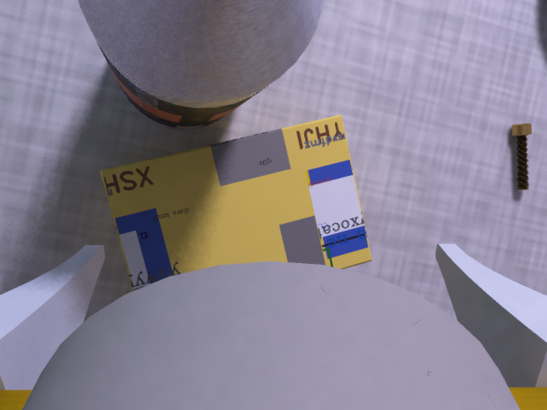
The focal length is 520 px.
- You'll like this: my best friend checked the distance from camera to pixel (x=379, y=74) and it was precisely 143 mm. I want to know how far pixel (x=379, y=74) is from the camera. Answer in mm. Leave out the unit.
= 143
